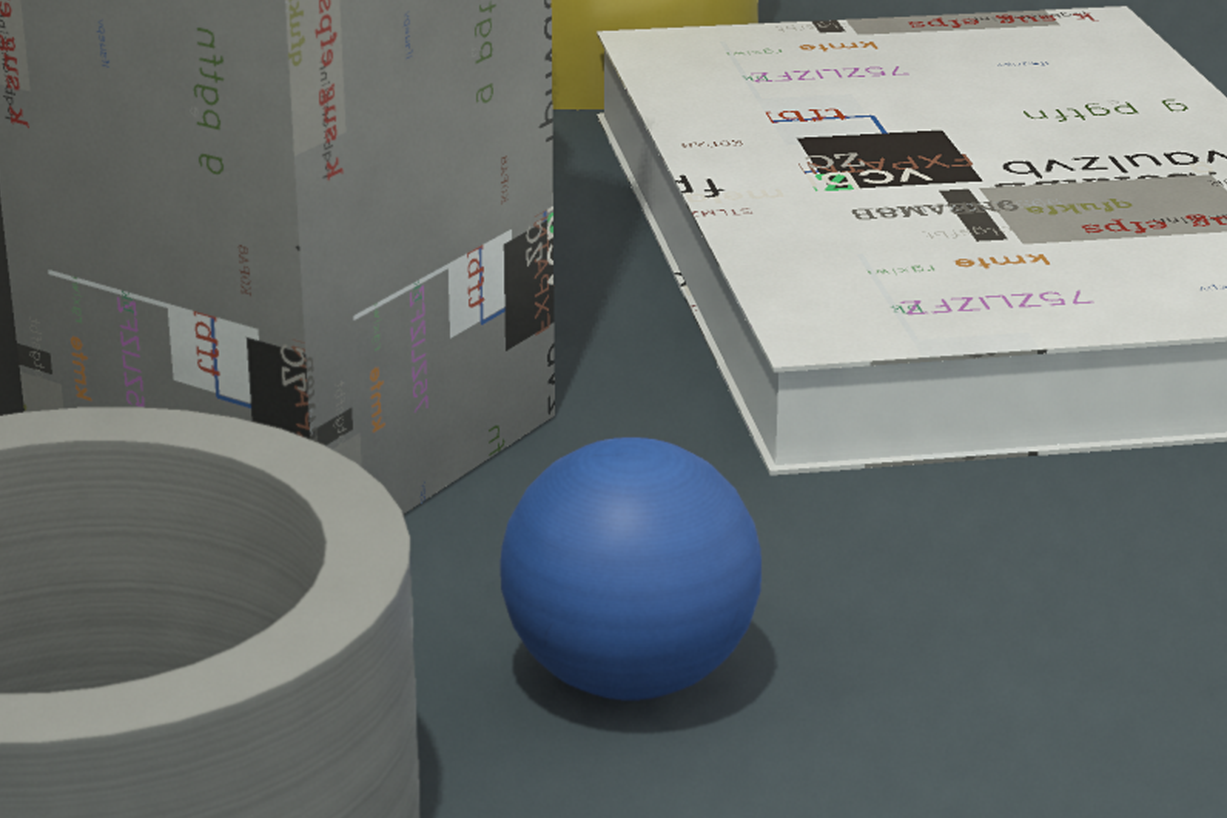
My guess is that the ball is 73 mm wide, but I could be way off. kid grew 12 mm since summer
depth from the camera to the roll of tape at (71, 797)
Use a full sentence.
The distance between the lens and the roll of tape at (71, 797) is 355 mm.

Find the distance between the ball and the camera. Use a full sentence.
The z-distance from the camera to the ball is 425 mm.

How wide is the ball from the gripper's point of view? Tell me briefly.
The width across the ball works out to 41 mm.

